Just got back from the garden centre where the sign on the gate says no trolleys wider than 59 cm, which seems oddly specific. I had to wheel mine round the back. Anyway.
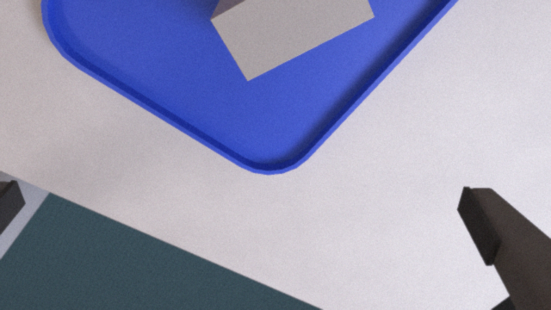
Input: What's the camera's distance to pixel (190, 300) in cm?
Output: 164.3 cm
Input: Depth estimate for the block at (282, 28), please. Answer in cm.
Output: 23.6 cm
